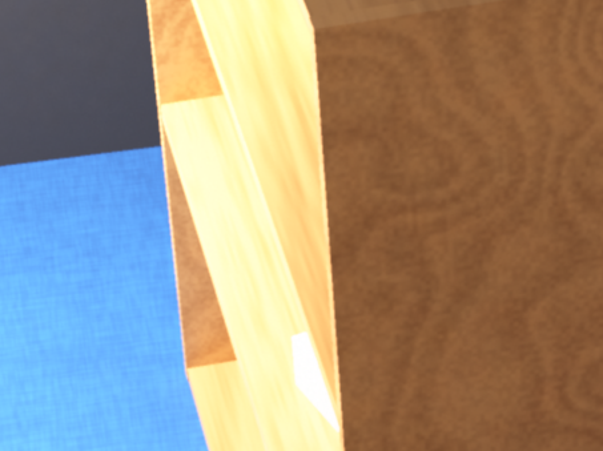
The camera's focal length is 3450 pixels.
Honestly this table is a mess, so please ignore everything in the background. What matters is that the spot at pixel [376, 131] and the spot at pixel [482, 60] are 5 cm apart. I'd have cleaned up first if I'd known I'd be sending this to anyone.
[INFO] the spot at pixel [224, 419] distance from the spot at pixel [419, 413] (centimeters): 64
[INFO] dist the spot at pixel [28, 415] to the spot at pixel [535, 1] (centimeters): 83
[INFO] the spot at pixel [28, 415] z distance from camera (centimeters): 209
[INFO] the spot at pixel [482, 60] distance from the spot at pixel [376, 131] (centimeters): 5
